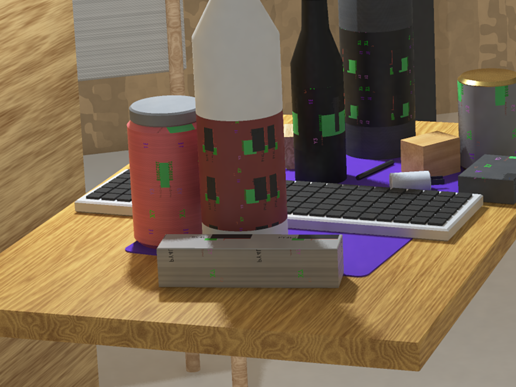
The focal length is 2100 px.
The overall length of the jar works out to 0.15 metres.
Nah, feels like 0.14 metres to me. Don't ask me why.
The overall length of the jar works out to 0.15 metres.
